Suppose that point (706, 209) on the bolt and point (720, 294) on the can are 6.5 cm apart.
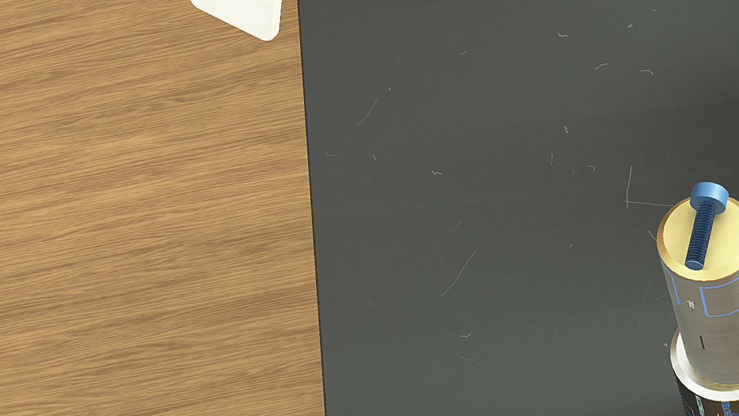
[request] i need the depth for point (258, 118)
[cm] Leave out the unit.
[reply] 332
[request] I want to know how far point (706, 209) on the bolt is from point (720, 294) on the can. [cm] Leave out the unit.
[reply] 6.5
